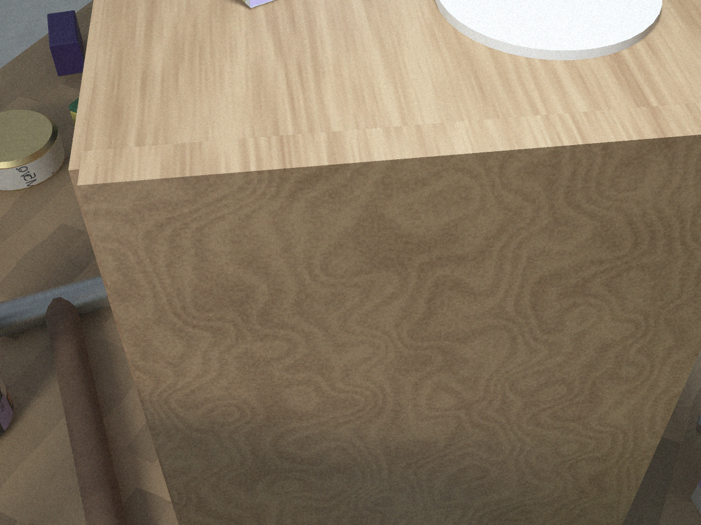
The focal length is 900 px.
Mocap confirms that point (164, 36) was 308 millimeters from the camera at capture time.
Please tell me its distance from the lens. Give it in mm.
308 millimeters
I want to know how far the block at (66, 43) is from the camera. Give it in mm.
roughly 877 millimeters
